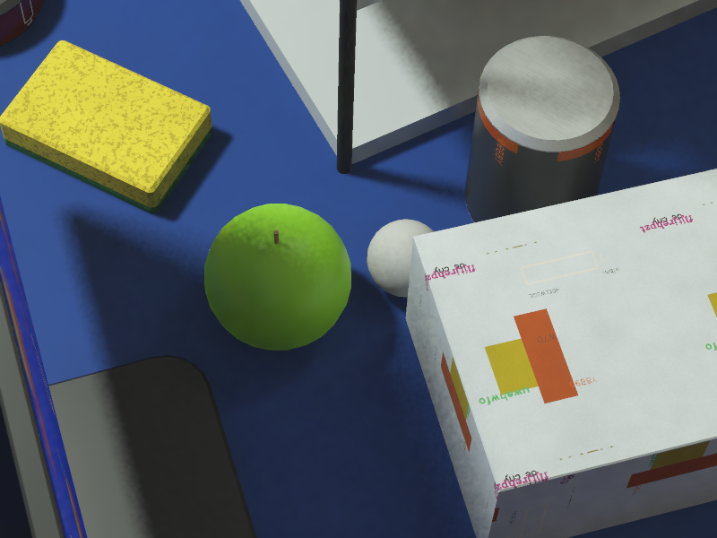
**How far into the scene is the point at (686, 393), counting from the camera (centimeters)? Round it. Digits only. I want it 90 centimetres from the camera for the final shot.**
85

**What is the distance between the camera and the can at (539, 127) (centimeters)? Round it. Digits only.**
90

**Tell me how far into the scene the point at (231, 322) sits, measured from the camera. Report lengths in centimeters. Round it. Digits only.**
92

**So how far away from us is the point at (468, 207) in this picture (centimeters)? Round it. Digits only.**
100

